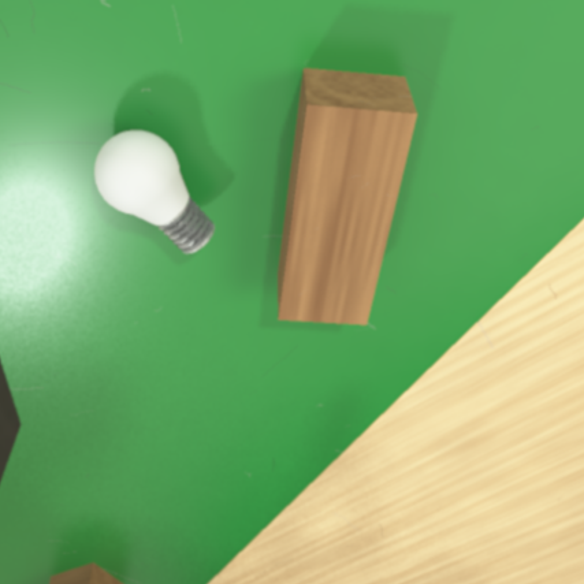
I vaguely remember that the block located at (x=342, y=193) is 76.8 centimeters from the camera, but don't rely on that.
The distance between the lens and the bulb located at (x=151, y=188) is 21.2 centimeters.
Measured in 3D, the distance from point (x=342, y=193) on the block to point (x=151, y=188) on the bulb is 5.5 centimeters.
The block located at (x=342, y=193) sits 21.6 centimeters from the camera.
